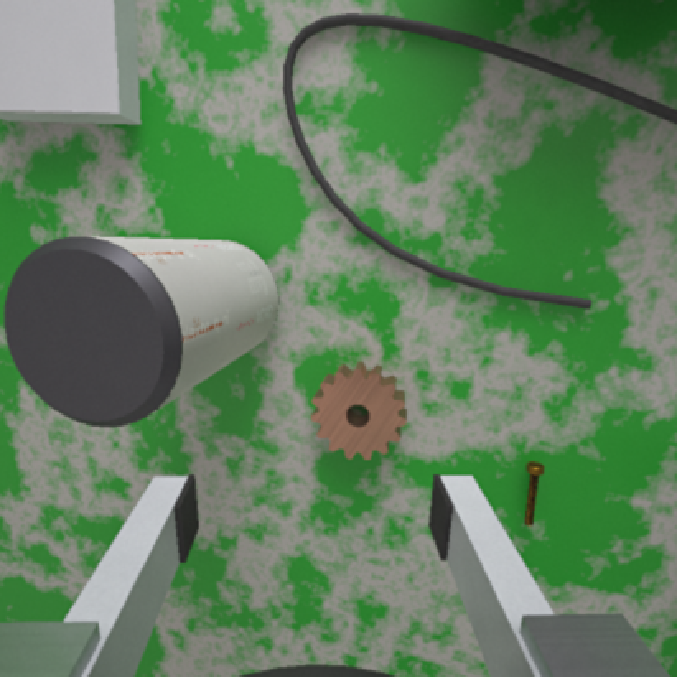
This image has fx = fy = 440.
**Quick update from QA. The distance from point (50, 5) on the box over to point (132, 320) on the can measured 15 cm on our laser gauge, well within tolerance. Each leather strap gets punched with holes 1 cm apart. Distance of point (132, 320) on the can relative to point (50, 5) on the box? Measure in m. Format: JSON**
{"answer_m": 0.15}

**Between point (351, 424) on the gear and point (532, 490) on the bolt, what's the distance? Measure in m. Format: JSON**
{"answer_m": 0.084}

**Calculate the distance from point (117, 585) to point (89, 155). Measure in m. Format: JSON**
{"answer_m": 0.188}

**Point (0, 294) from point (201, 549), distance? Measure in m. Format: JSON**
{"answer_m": 0.164}

